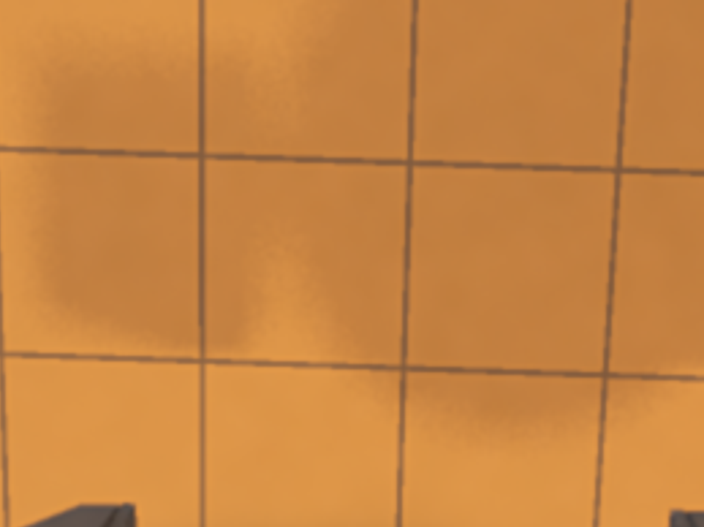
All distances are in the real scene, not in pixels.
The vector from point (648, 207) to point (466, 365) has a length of 3cm.
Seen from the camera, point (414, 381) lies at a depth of 16cm.
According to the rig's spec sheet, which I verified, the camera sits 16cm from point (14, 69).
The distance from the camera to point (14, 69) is 16cm.
